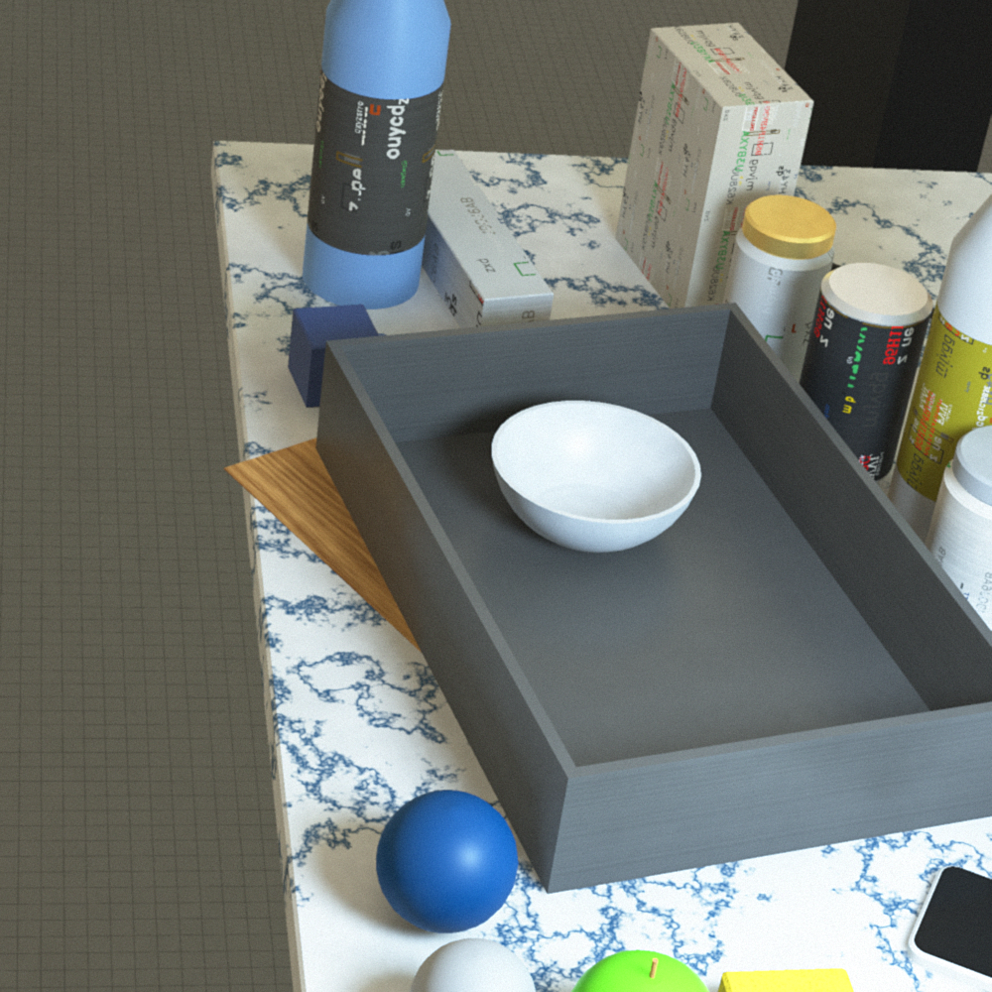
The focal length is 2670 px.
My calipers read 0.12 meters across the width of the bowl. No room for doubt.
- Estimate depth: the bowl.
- 1.58 meters
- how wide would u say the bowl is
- 0.12 meters
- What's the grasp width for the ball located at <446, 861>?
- 0.07 meters
